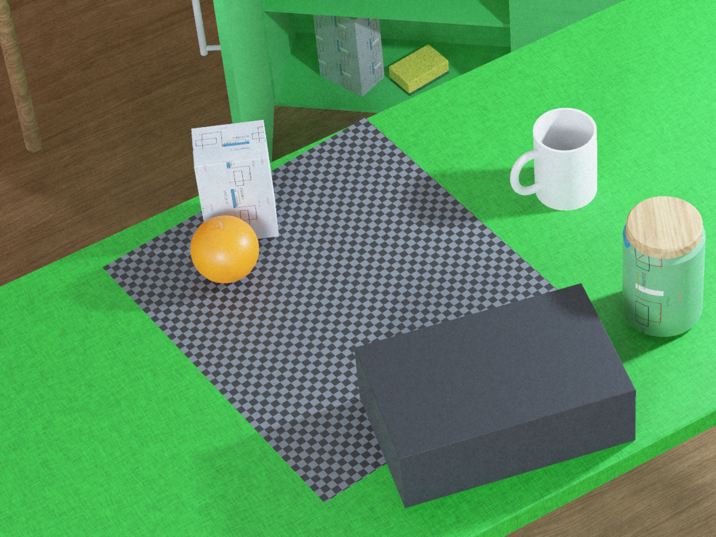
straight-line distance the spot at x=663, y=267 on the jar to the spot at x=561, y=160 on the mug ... 0.8 ft
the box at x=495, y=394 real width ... 0.6 ft
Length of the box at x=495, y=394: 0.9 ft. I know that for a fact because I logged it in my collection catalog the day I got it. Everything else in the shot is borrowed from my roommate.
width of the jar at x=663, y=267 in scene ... 0.3 ft
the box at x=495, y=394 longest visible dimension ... 0.9 ft
